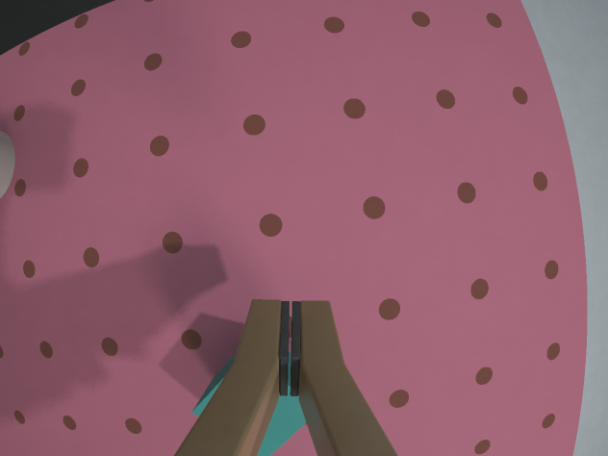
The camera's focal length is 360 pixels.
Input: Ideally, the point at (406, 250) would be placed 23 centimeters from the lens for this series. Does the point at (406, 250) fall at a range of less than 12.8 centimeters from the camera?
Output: No
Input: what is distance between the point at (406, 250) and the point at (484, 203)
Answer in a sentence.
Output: The vector from the point at (406, 250) to the point at (484, 203) has a length of 5.2 centimeters.
